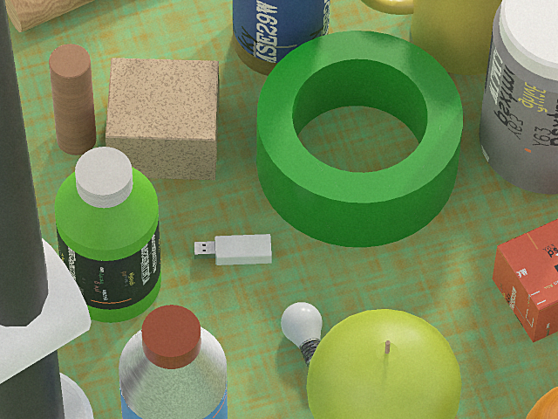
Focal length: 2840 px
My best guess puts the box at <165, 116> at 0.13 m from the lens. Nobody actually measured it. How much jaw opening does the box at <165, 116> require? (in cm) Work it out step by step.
Distance from the camera ≈ 159.7 cm
Edges: (108, 117), (217, 120)
Size in pixels = √((217 − 108)² + (120 − 117)²) = 109 px
Physical size = distance from the camera × size in pixels ÷ focal length = 159.7 × 109 ÷ 2840 = 6.1 cm
